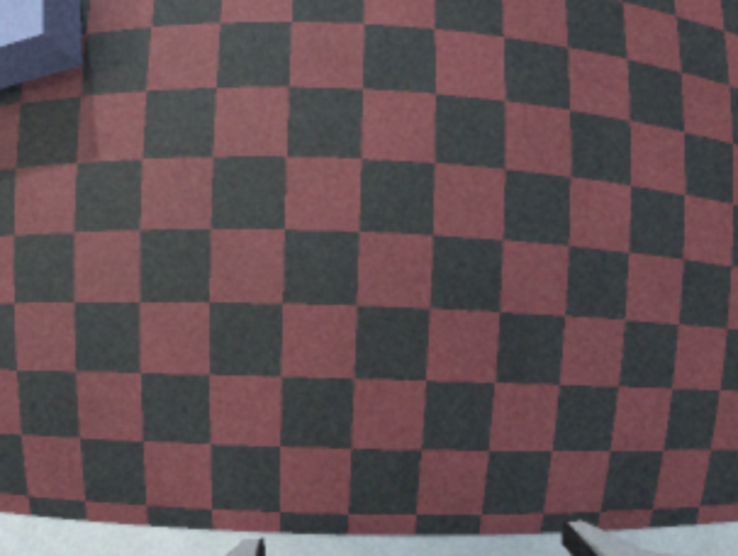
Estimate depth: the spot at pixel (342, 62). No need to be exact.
16 cm
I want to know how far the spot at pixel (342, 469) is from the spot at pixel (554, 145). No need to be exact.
11 cm
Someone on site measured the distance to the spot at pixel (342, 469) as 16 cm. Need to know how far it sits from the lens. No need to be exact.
16 cm
